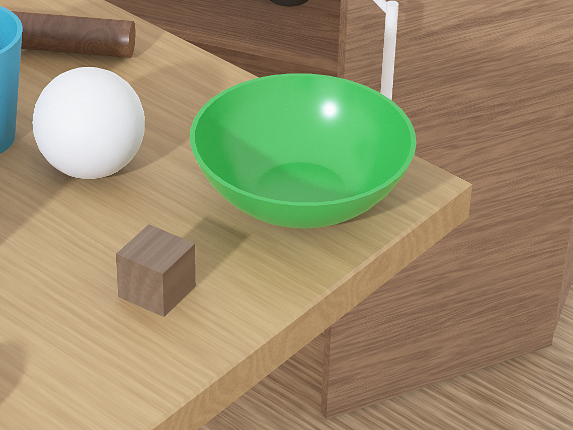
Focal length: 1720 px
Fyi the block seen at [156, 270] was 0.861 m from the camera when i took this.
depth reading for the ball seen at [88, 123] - 0.925 m
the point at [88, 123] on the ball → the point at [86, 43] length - 0.14 m
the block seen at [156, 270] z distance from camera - 0.861 m
